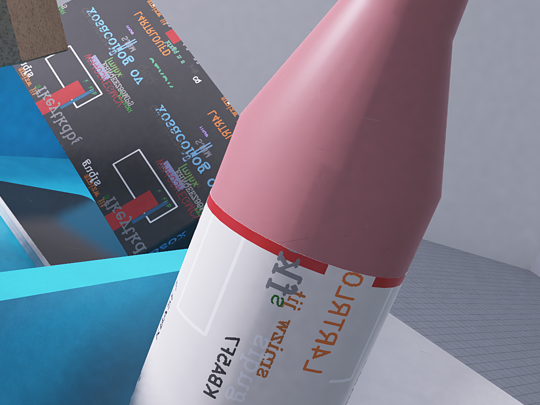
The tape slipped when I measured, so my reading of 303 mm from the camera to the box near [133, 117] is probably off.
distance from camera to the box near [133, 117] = 413 mm
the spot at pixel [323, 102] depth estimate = 183 mm
